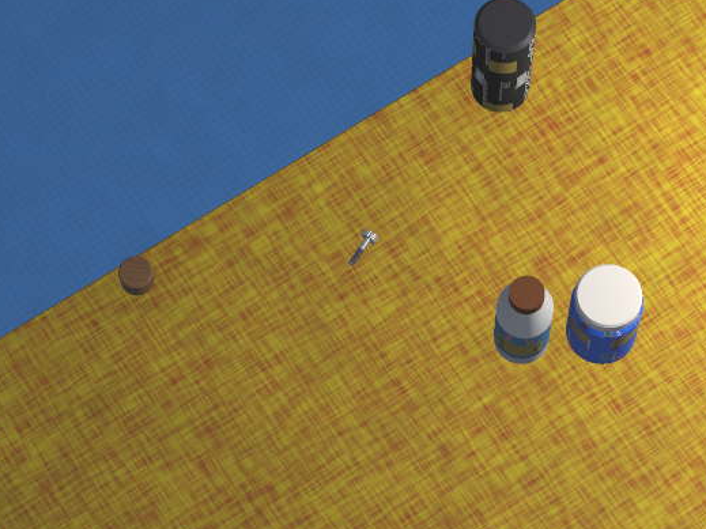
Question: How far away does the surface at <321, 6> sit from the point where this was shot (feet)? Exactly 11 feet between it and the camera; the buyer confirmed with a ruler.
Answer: 11

